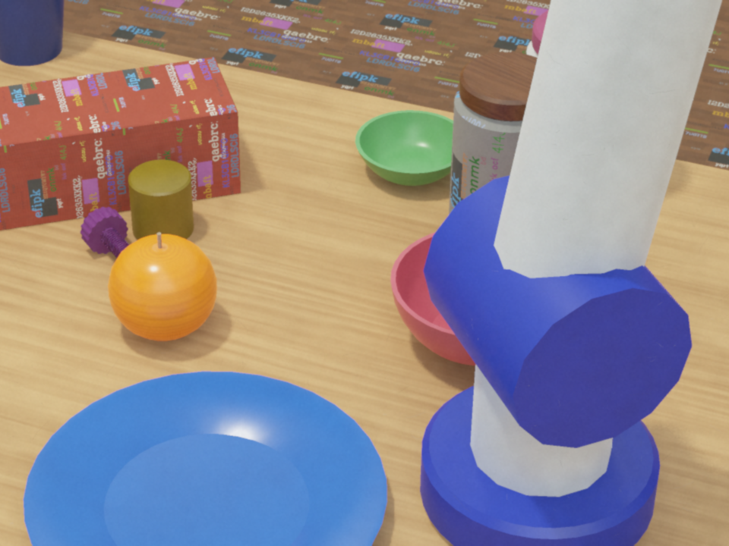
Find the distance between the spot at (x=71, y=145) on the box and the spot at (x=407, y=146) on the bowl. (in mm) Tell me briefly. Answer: About 240 mm apart.
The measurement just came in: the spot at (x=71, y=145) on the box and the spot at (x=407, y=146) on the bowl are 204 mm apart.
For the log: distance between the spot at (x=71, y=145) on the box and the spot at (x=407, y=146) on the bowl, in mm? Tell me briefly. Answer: 204 mm
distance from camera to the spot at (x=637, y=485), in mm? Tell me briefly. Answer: The depth is 827 mm.
